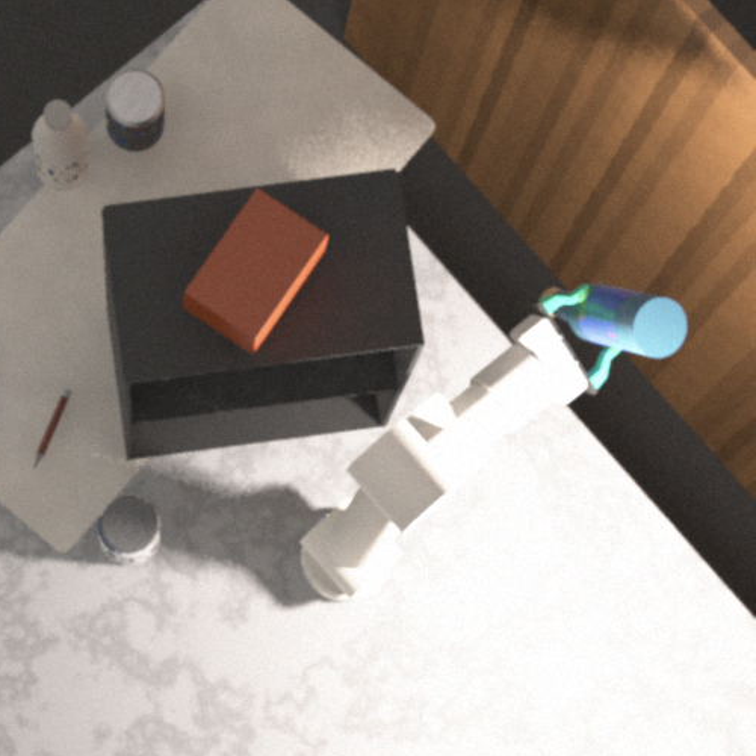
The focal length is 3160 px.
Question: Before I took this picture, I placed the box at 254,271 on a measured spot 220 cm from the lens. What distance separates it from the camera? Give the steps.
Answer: Depth = 220.0 cm (given)
So the depth is 220.0 cm.
